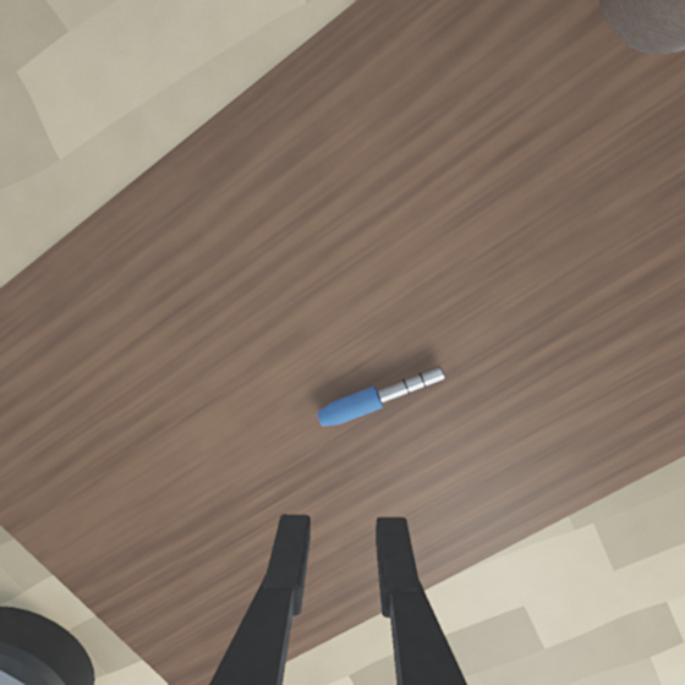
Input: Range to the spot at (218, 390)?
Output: 184 millimeters
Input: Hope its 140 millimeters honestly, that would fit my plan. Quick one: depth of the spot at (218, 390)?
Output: 184 millimeters
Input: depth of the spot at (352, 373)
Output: 182 millimeters
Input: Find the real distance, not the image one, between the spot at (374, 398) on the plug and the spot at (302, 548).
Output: 97 millimeters
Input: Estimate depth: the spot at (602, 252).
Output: 167 millimeters
